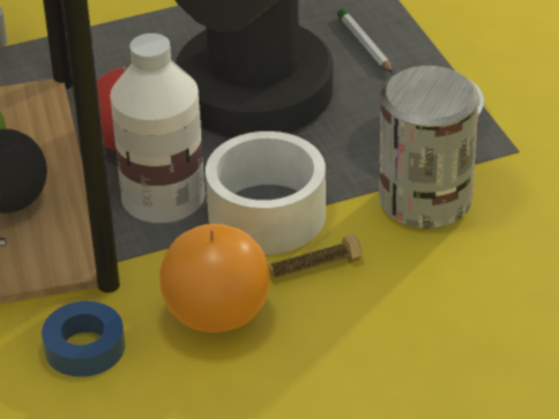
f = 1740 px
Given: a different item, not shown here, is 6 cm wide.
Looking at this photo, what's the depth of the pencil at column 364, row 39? approximately 154 cm
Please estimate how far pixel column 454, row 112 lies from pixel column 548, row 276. approximately 15 cm
